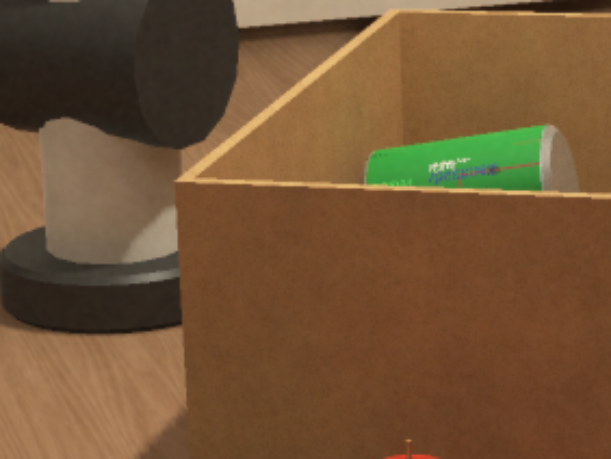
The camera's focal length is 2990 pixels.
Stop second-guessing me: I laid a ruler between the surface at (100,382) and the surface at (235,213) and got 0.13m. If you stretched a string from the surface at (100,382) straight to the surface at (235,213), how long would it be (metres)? Using the given value, 0.13m.
